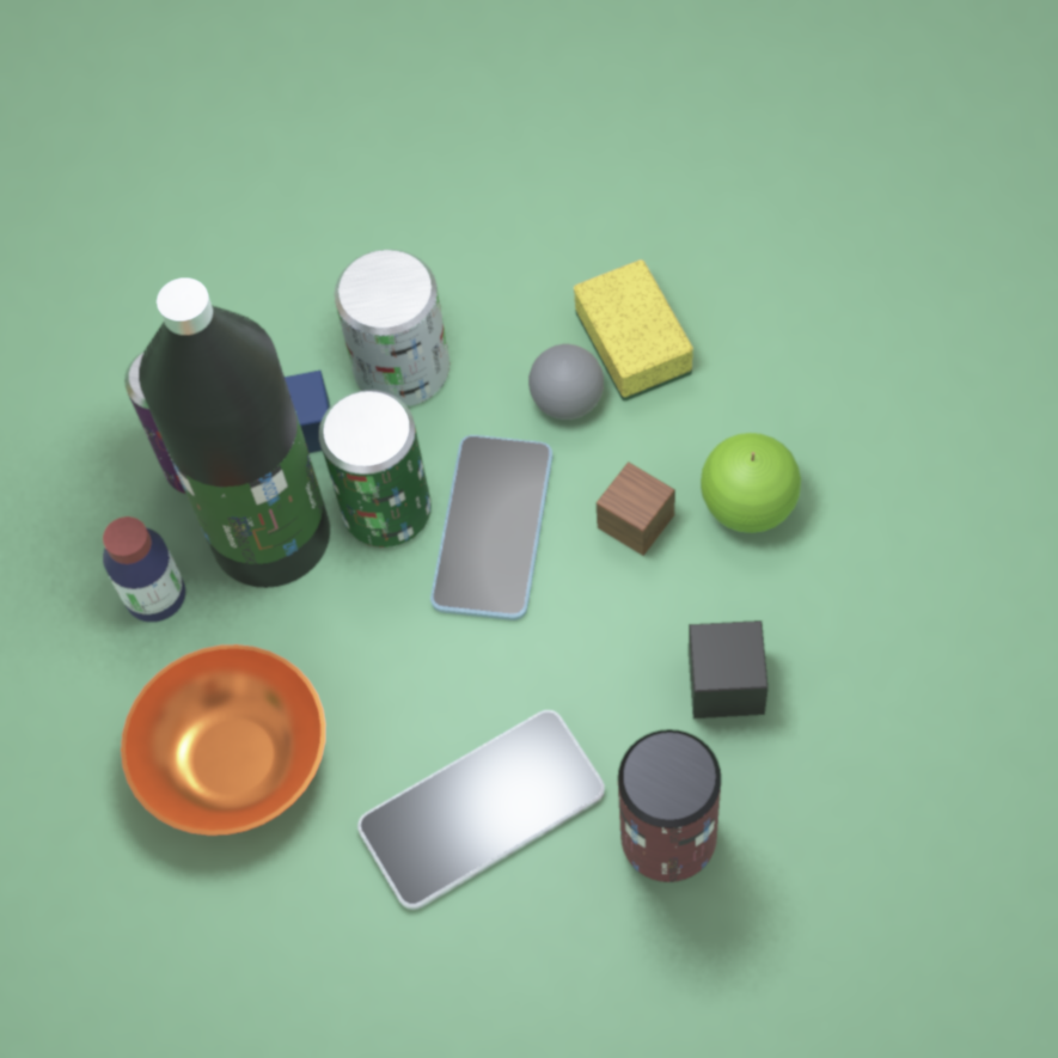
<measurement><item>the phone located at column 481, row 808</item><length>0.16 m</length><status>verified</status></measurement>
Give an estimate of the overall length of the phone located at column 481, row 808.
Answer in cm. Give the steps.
Physical size = 16.0 cm (given)
So the length is 16.0 cm.
